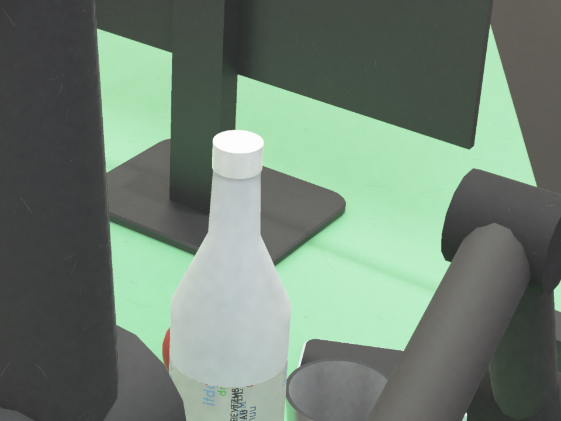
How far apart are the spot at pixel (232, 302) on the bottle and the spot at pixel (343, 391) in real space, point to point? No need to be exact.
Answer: about 19 centimetres
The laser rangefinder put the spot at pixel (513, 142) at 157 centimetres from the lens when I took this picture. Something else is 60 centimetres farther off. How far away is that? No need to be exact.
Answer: 217 centimetres
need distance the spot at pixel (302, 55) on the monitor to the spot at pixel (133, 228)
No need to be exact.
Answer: about 23 centimetres
